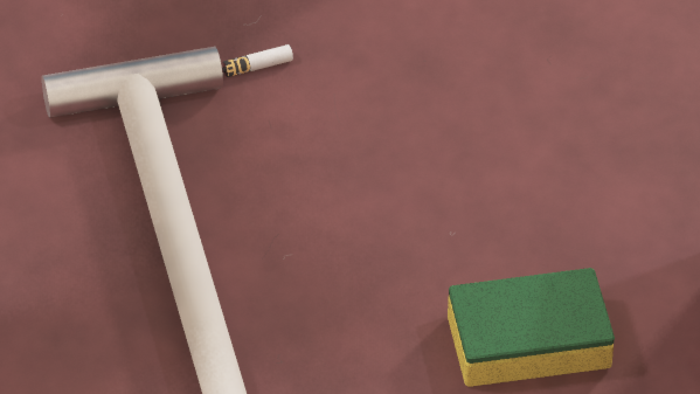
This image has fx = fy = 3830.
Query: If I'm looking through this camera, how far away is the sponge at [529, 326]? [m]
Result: ~2.24 m
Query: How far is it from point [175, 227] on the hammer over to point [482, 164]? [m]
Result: ~0.2 m
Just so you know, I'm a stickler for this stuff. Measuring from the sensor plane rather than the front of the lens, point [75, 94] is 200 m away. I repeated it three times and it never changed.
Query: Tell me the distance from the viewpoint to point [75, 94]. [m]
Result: About 2.38 m, going by the photo. Is 200 m a typo?
